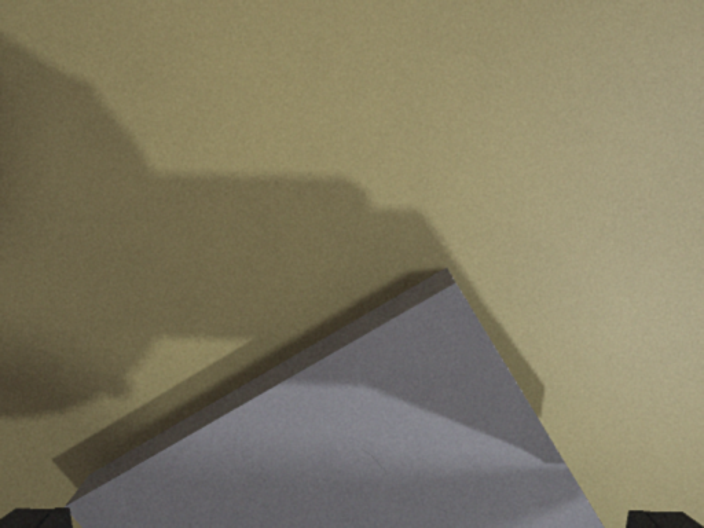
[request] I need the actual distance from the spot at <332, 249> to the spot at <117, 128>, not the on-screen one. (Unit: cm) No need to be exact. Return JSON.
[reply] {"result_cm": 4}
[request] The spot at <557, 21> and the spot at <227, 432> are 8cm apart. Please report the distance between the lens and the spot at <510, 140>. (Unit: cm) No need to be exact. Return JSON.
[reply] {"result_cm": 8}
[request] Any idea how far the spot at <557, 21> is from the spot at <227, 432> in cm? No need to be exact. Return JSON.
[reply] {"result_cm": 8}
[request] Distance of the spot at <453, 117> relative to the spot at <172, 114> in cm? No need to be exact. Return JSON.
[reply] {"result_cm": 4}
